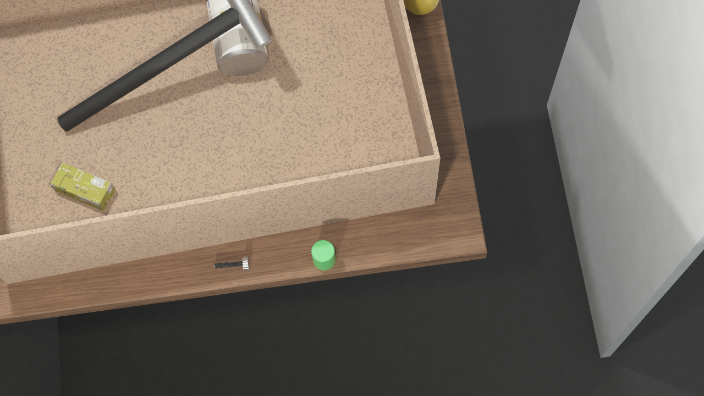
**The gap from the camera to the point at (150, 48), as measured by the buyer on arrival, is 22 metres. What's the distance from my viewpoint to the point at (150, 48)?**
It looks closer to 1.69 metres, so I'd double-check that 22 metres.

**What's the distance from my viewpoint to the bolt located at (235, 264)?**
1.56 metres

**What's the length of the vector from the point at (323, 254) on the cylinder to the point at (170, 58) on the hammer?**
0.35 metres

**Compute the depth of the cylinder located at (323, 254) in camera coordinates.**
1.53 metres

